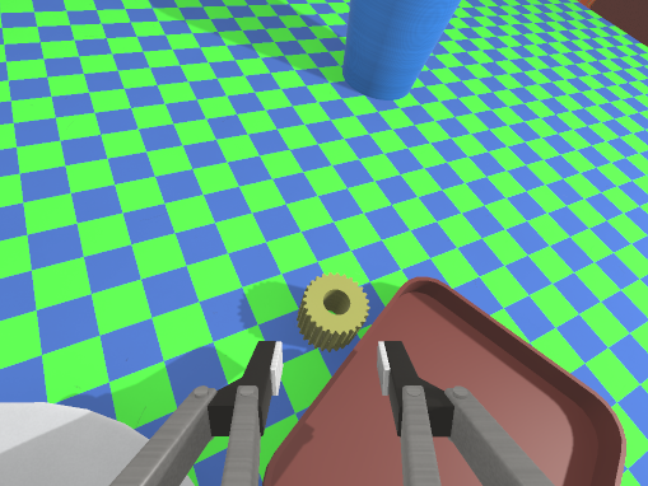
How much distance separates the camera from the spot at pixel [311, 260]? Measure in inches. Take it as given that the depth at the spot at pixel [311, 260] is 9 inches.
9 inches
